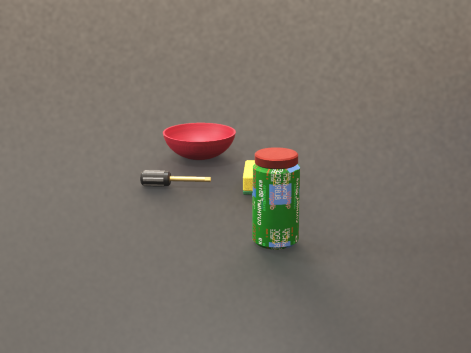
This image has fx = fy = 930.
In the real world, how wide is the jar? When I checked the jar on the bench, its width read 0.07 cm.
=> 0.07 cm can't be right. It looks like about 0.07m.
